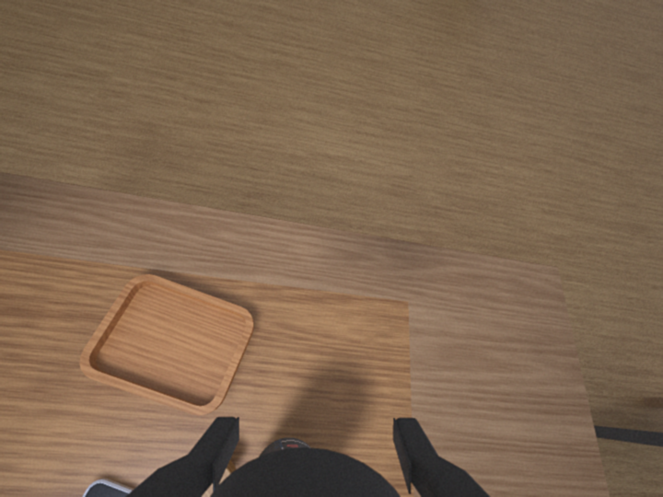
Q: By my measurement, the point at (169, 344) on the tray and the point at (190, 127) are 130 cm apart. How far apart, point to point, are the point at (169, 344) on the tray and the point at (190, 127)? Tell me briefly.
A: 130 cm
